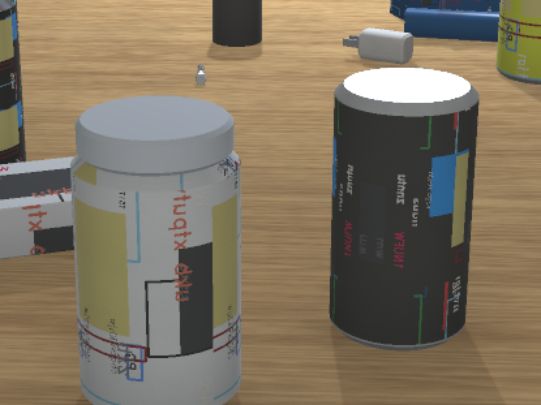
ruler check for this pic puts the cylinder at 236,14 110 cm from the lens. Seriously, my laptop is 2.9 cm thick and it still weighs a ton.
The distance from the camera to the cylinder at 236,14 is 110 cm.
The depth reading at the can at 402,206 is 59.1 cm.
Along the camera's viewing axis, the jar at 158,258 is 52.5 cm out.
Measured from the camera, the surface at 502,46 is 102.2 cm away.
